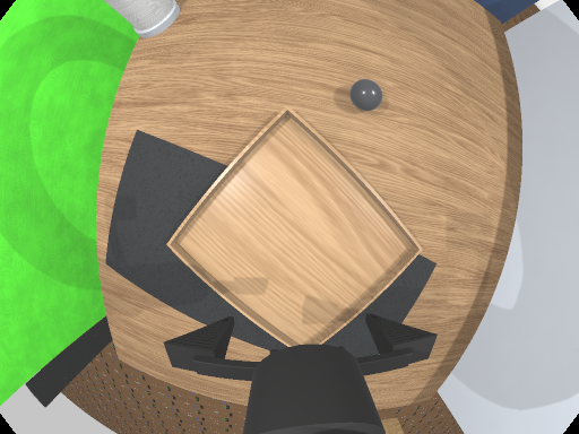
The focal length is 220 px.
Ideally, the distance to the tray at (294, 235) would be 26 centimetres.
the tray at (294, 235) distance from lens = 27.8 centimetres
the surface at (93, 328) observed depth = 87.5 centimetres
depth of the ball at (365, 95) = 21.8 centimetres
